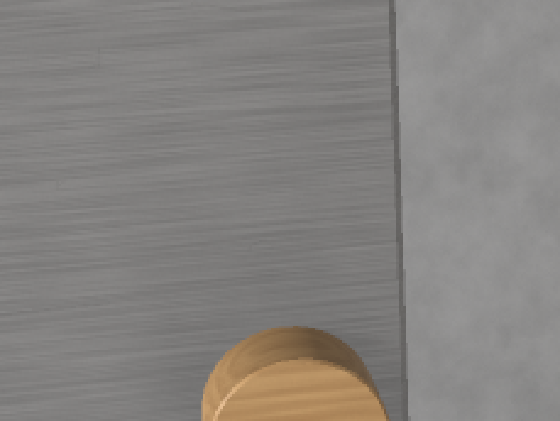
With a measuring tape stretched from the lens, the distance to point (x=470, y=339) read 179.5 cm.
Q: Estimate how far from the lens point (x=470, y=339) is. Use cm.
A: 179.5 centimeters
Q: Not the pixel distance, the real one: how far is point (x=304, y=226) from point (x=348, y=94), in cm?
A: Approximately 4.4 centimeters
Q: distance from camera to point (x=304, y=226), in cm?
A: Approximately 41.9 centimeters
